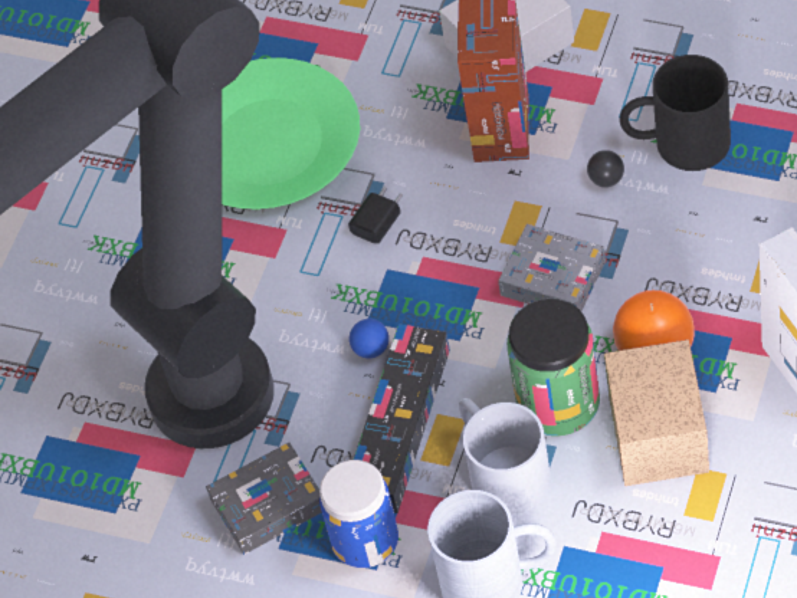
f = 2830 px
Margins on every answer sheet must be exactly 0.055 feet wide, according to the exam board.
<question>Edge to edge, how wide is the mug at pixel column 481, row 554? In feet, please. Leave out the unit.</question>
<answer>0.4</answer>
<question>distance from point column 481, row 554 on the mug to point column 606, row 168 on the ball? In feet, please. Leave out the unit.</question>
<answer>1.5</answer>
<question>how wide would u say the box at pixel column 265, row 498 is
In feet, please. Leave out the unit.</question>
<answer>0.3</answer>
